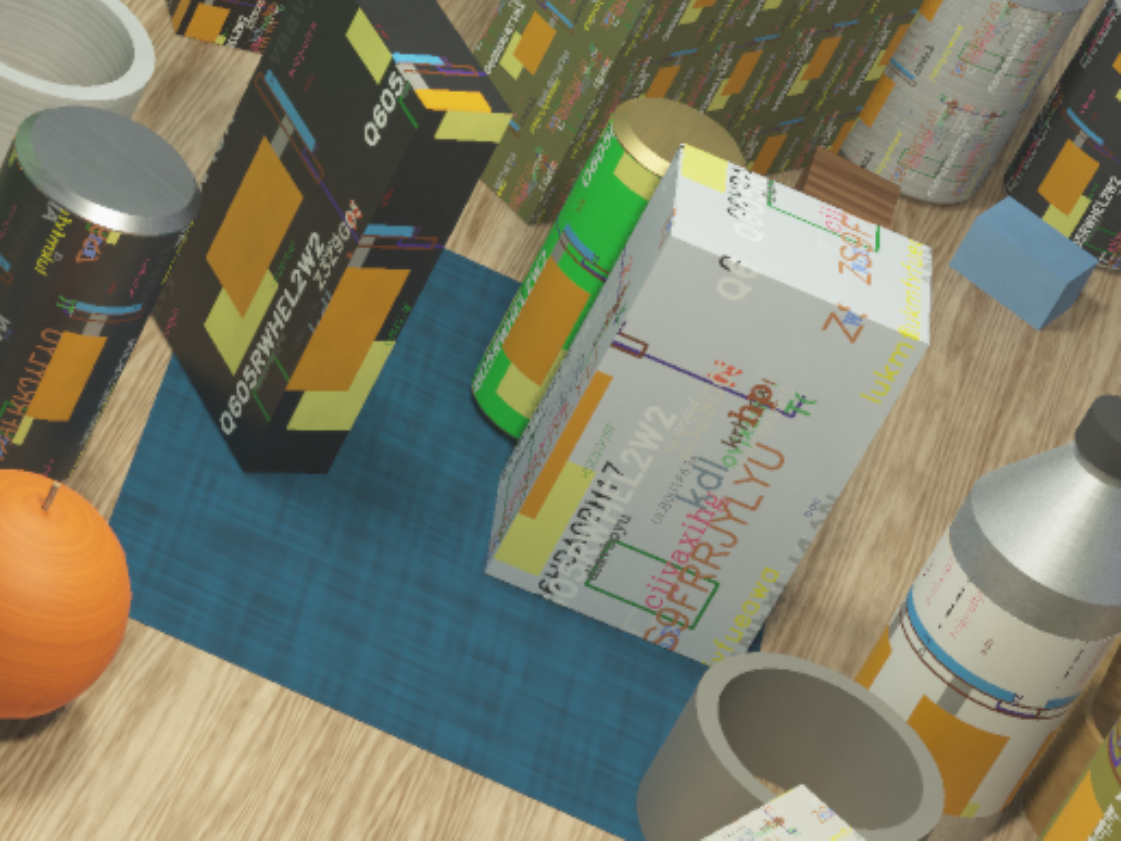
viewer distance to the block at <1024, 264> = 2 m
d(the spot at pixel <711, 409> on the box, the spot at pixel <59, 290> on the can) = 0.24 m
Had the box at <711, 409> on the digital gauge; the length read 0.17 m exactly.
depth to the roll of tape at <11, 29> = 1.87 m
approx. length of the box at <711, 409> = 0.17 m
